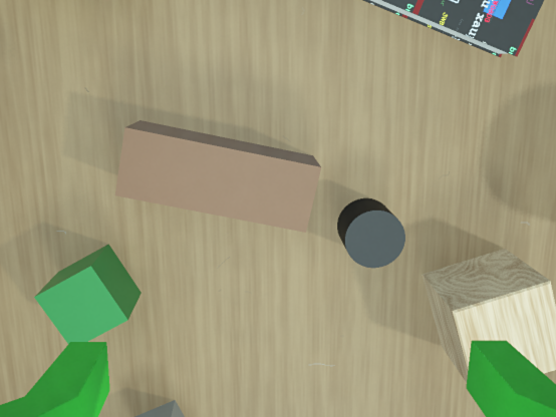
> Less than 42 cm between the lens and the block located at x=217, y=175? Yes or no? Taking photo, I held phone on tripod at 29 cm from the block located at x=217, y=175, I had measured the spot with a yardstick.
yes
